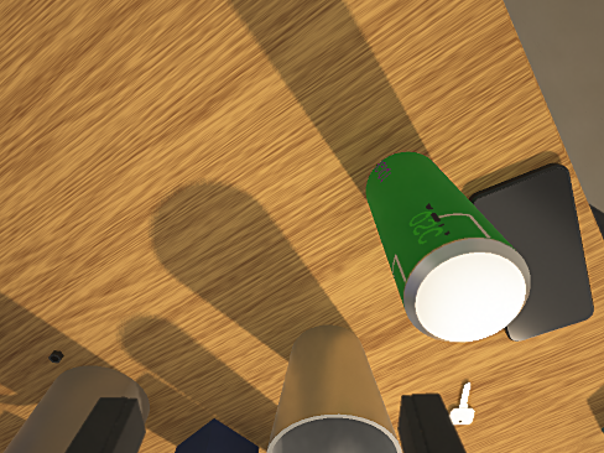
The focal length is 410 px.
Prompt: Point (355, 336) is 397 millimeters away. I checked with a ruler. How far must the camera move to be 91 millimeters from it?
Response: 306 millimeters

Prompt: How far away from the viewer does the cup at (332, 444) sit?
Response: approximately 365 millimeters

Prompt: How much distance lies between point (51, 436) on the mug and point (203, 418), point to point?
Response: approximately 151 millimeters

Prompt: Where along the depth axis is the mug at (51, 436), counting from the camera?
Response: approximately 349 millimeters

